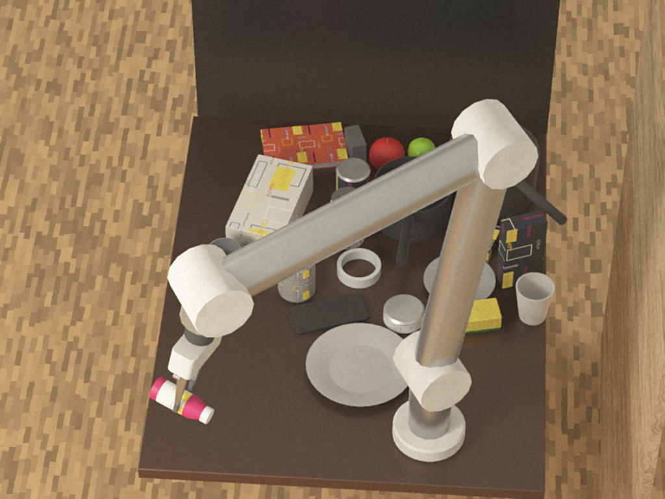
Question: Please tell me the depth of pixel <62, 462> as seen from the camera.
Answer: 5.52 m

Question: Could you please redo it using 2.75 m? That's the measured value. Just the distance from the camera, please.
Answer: 2.75 m

